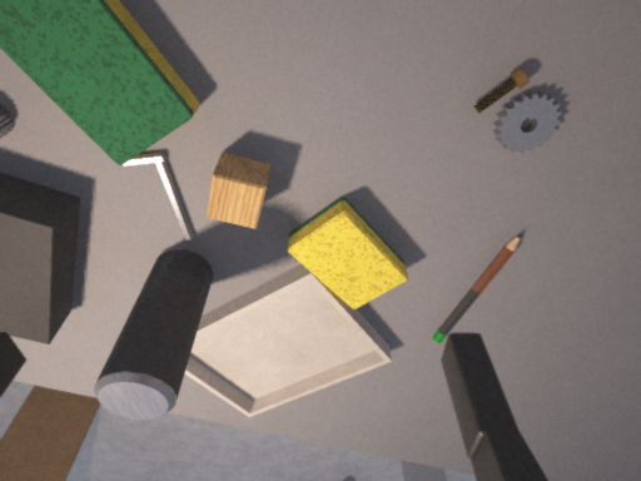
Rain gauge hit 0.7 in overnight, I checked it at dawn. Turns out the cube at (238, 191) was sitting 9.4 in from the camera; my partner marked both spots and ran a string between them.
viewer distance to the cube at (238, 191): 9.4 in
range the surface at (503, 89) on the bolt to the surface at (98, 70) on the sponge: 8.7 in
